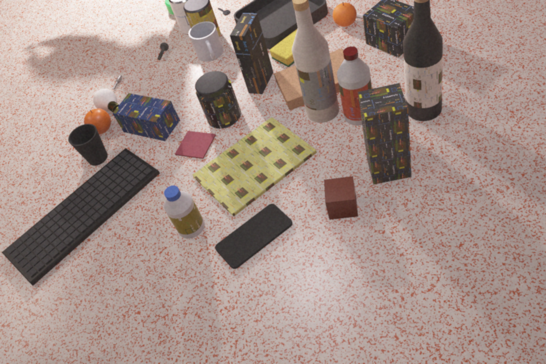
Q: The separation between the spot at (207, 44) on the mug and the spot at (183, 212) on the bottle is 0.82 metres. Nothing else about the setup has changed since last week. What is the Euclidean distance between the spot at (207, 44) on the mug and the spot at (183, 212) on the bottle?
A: 0.82 metres
